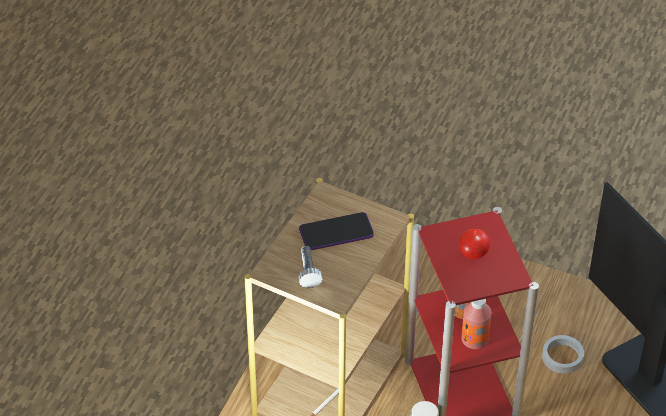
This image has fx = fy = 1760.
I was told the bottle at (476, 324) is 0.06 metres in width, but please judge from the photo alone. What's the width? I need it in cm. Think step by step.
Depth ≈ 381.2 cm
Edges: (462, 322), (489, 325)
Apparent size = √((489 - 462)² + (325 - 322)²) = 27 px
Actual size = depth · apparent size / focal length = 381.2 · 27 / 1760 = 5.8 cm
